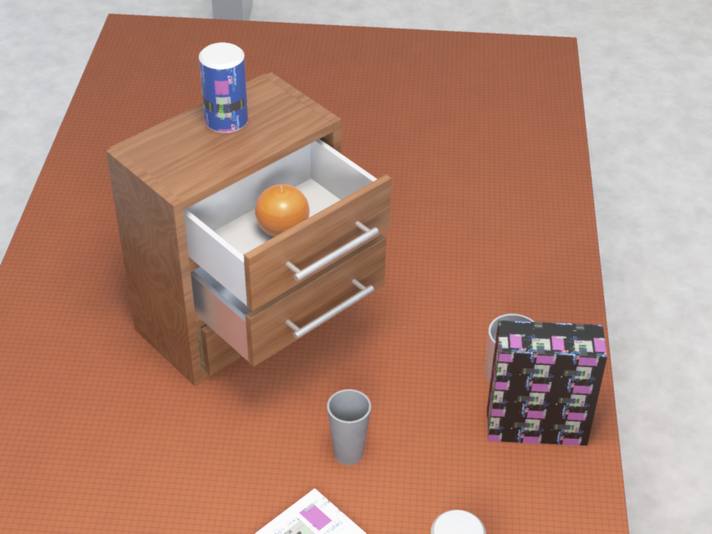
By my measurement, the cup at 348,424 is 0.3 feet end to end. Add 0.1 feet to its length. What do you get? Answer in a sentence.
That comes to 0.4 feet.
